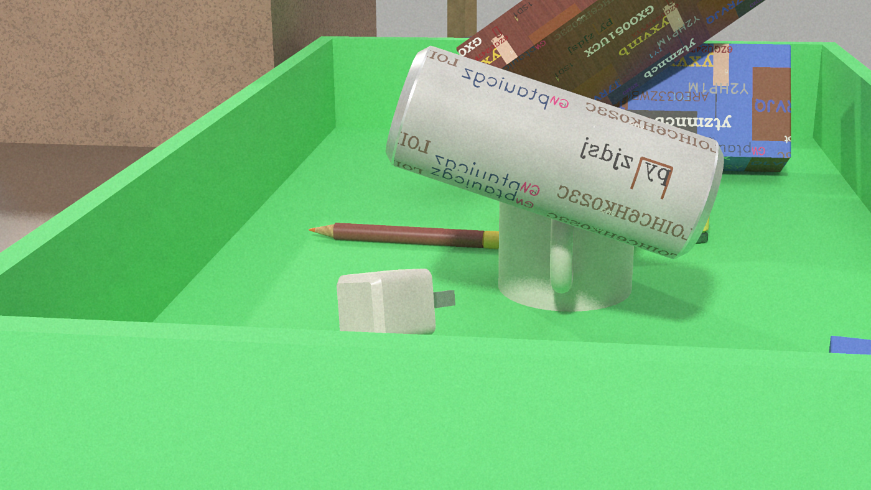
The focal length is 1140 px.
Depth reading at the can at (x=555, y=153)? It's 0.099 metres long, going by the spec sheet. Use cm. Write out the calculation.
Actual size = 9.9 cm, as given
Endpoints: (398, 101), (712, 205)
Size in the image = √((712 − 398)² + (205 − 101)²) = 331 px
Distance = focal length × actual size ÷ size in the image = 1140 × 9.9 ÷ 331 = 34.1 cm
